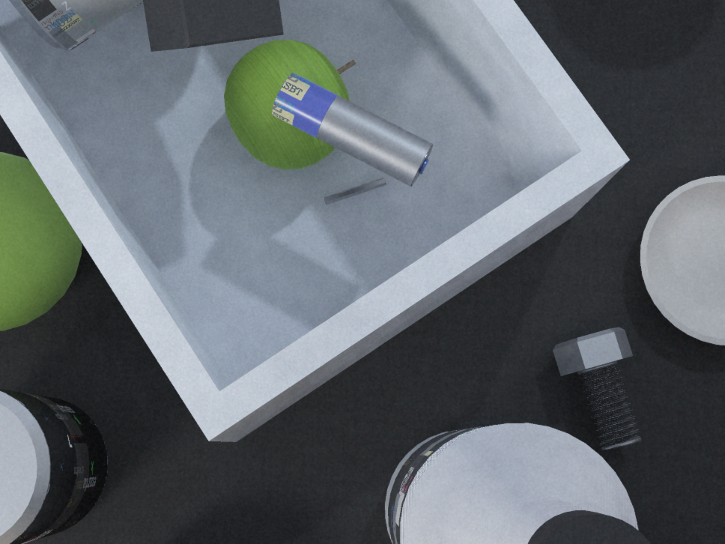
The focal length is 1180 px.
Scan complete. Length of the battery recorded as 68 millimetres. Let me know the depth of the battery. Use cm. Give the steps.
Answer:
Physical span = 6.8 cm (from the question)
Edges: (279, 91), (424, 166)
Apparent span = √((424 - 279)² + (166 - 91)²) = 163 px
Depth = focal length × physical span / apparent span = 1180 × 6.8 / 163 = 49.2 cm
